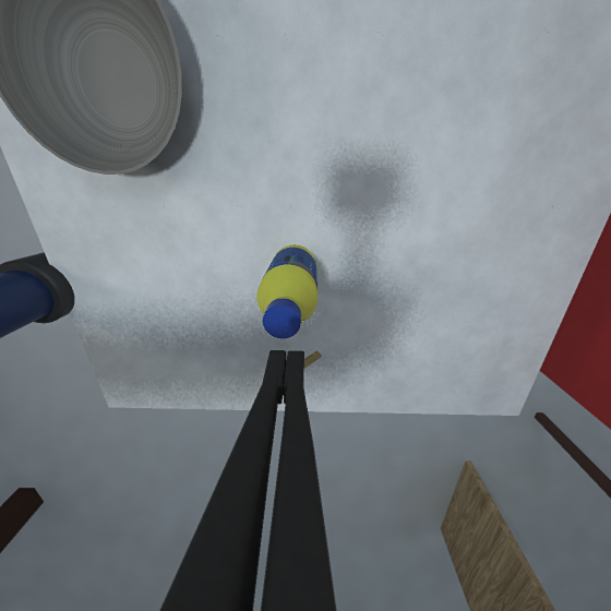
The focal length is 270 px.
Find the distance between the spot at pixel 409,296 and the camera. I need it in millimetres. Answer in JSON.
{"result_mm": 359}
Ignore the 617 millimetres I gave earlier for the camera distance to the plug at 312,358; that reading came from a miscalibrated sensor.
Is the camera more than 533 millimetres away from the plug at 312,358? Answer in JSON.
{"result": false}
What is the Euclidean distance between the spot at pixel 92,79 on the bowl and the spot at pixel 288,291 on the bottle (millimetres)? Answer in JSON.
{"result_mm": 298}
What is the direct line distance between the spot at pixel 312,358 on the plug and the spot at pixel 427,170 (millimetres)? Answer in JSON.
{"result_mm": 281}
